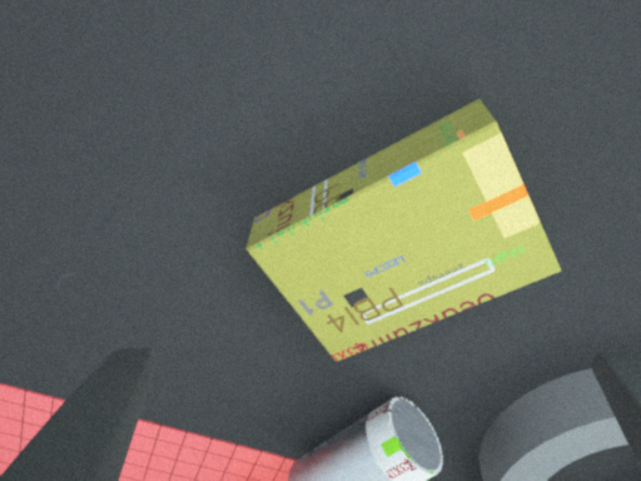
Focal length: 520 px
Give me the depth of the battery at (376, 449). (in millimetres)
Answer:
203
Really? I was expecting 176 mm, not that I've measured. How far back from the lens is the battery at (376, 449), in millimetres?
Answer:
203
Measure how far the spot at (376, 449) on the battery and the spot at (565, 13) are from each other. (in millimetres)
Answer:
163
